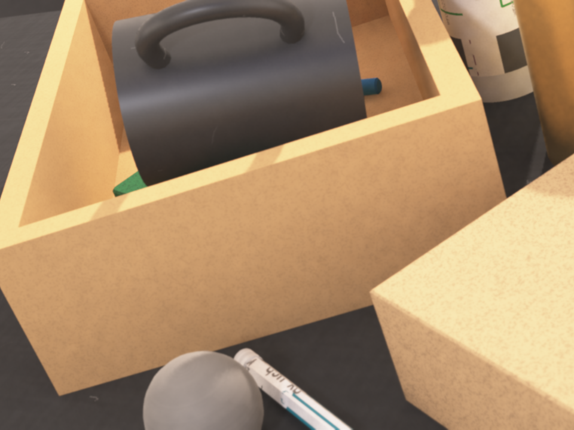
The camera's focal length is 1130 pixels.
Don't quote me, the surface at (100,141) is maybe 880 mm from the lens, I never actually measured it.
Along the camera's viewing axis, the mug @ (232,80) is 465 mm out.
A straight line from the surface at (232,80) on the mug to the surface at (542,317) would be 181 mm long.
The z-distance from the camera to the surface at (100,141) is 618 mm.
